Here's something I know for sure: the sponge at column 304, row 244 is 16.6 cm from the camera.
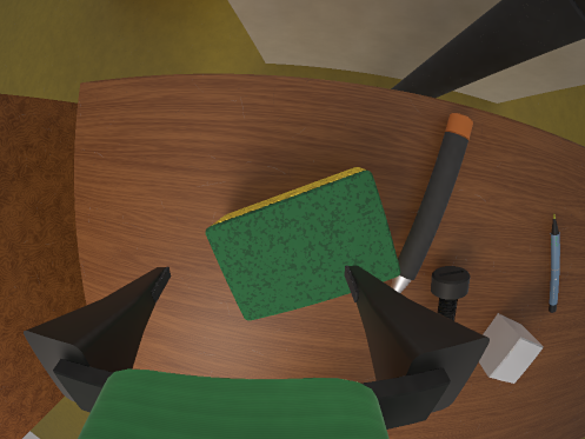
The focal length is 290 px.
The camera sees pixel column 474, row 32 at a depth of 30.2 cm.
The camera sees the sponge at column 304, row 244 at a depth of 16.6 cm.
